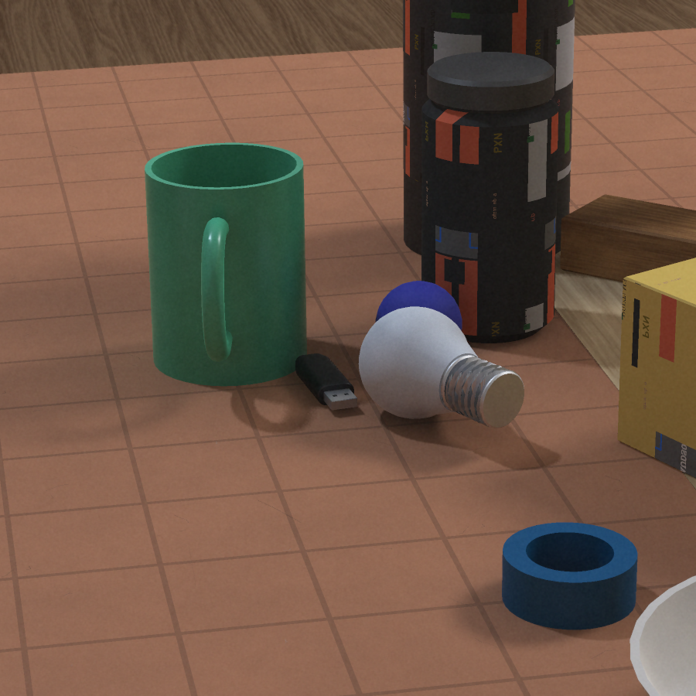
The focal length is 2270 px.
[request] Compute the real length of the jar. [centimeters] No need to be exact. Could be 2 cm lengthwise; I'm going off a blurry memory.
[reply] 14 cm
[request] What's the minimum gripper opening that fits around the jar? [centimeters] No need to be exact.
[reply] 6 cm
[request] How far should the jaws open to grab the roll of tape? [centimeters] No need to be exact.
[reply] 5 cm
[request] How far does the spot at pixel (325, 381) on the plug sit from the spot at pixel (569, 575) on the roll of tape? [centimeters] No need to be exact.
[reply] 22 cm
